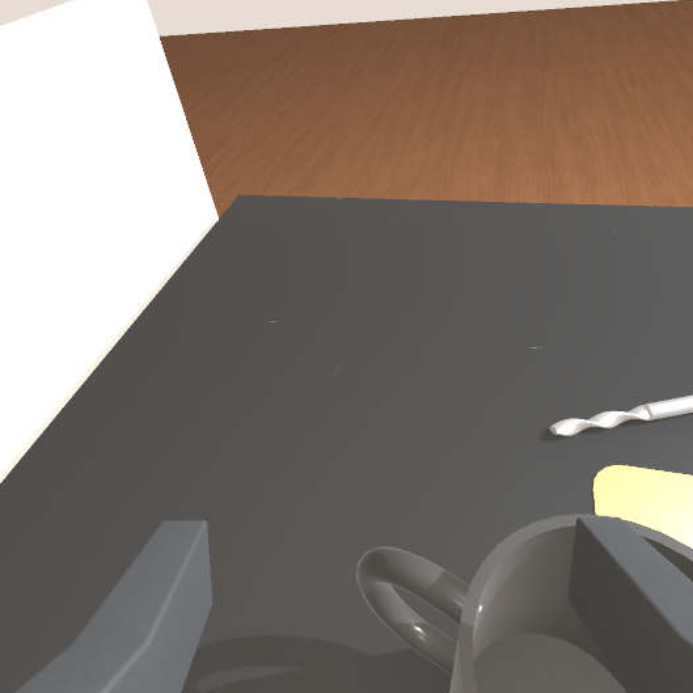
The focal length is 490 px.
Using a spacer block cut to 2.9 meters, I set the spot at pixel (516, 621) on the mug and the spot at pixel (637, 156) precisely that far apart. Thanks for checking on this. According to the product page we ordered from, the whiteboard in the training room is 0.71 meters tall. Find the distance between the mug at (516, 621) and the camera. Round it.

0.24 meters

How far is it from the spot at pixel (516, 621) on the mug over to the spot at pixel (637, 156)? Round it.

2.9 meters

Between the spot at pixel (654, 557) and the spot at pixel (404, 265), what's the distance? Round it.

0.42 meters

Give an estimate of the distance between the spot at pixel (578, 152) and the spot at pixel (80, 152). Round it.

2.75 meters

